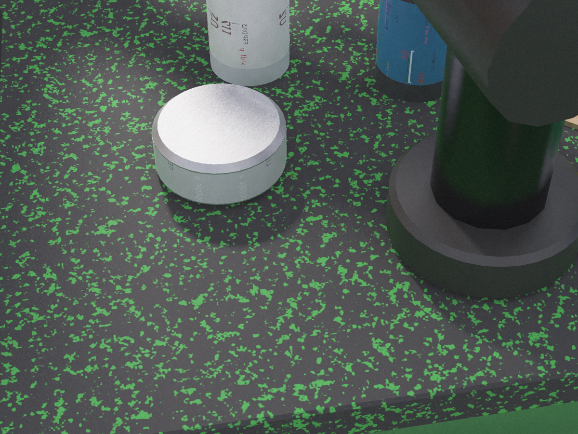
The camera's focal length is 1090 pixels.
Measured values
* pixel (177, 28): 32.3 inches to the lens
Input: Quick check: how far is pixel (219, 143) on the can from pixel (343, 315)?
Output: I get 5.3 inches.
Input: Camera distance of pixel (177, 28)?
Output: It's 32.3 inches away.
